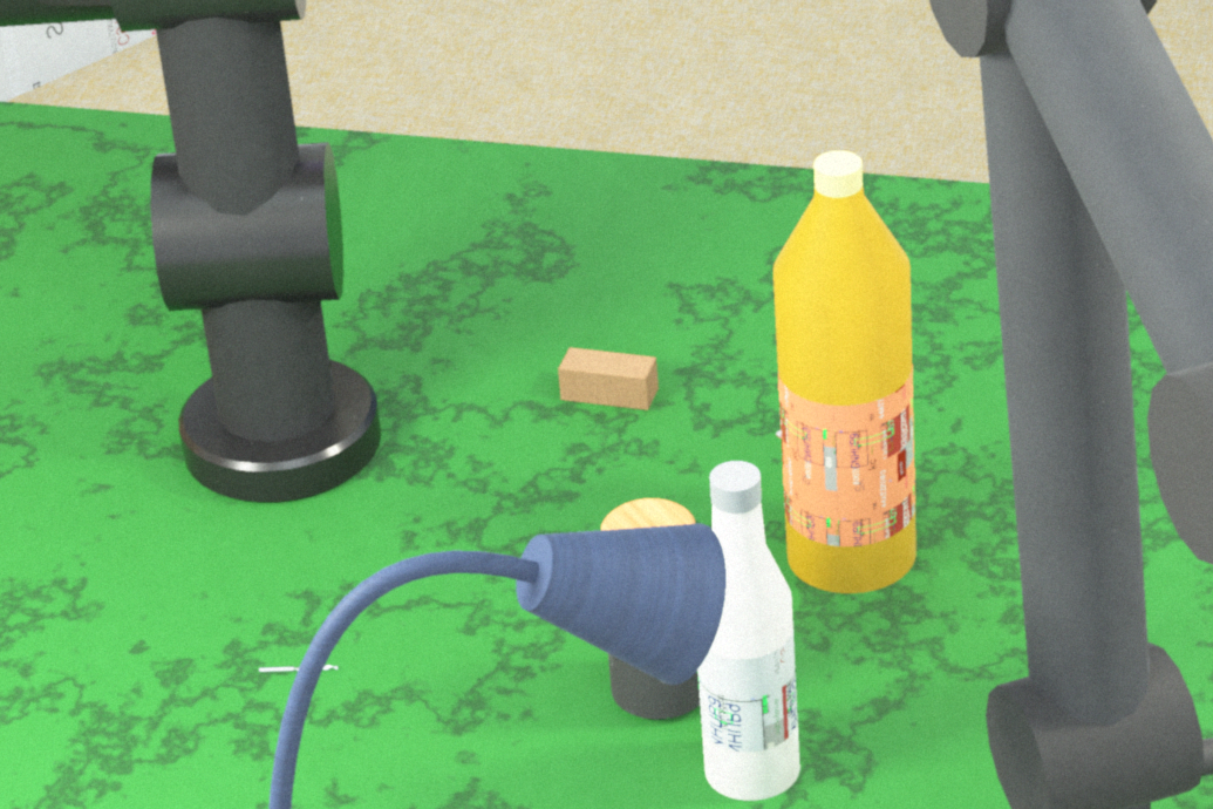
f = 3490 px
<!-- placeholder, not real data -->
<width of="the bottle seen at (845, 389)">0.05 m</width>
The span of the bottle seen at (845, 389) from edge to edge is 0.09 m.
